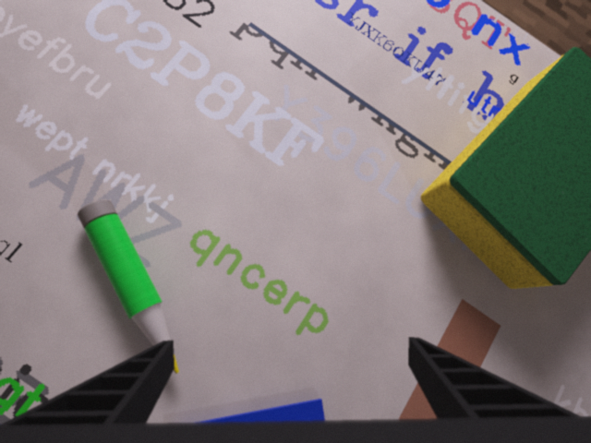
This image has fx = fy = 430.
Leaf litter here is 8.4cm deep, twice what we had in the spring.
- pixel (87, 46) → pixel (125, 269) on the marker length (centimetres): 12.6
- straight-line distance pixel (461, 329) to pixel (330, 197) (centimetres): 9.9
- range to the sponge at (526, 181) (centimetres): 20.7
